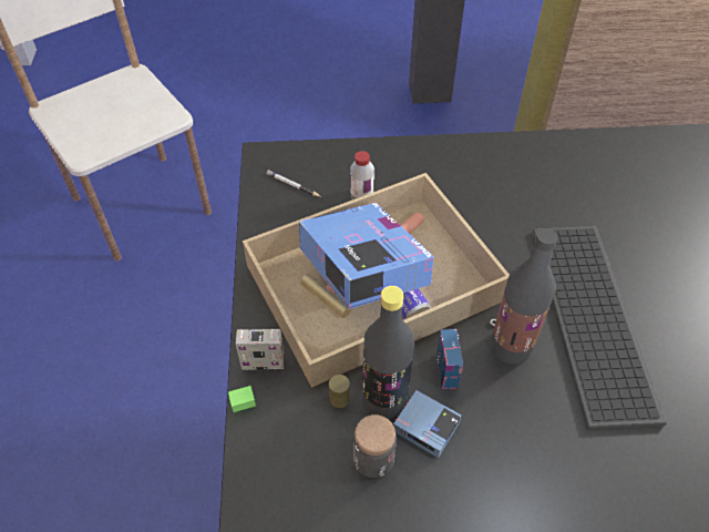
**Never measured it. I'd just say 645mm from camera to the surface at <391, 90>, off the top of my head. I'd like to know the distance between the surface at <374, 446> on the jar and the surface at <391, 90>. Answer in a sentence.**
The vector from the surface at <374, 446> on the jar to the surface at <391, 90> has a length of 2416mm.

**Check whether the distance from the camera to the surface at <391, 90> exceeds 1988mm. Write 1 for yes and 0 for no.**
1

